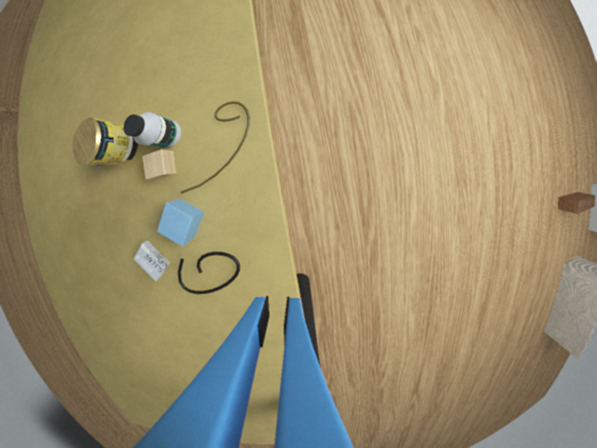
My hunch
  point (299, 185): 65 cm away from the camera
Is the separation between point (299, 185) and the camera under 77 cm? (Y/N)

N

